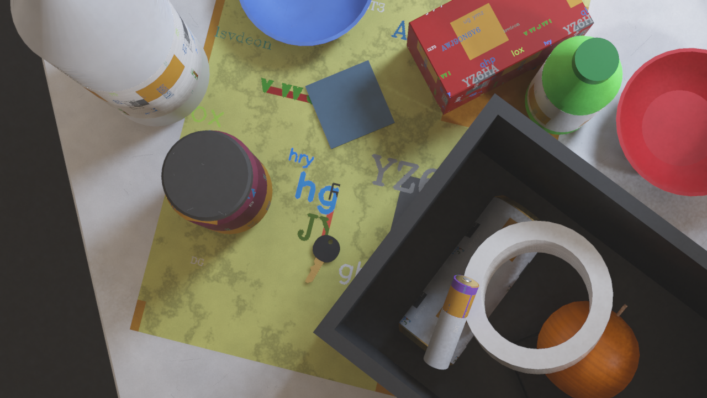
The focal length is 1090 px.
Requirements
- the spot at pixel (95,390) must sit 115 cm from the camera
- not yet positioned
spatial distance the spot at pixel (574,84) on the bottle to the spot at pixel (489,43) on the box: 9 cm
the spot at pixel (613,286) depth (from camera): 88 cm
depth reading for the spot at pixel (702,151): 89 cm
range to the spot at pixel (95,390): 160 cm
